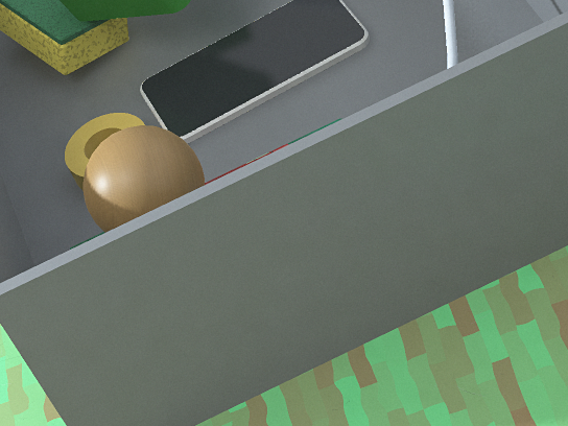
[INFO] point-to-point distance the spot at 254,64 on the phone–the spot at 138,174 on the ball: 25.9 cm.
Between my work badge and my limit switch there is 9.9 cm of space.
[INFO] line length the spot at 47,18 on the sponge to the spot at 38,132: 8.4 cm.
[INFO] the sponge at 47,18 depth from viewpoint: 125.3 cm.
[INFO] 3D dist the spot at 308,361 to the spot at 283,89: 24.2 cm.
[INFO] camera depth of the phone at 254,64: 121.9 cm.
